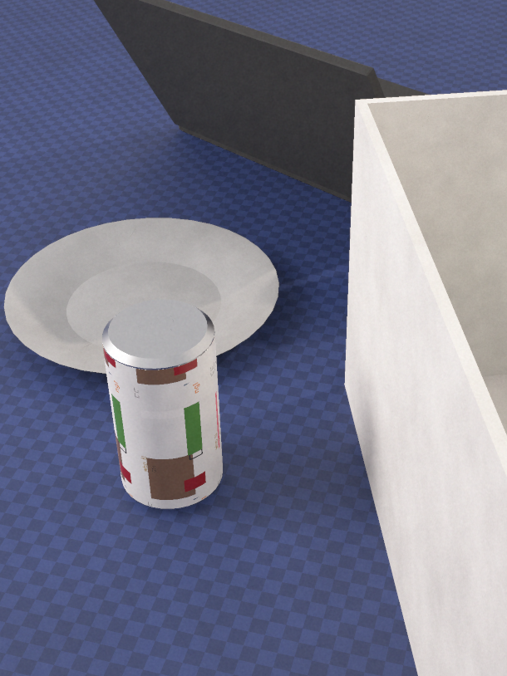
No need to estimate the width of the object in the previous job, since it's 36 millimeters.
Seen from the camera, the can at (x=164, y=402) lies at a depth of 601 millimeters.
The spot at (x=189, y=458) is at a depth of 633 millimeters.
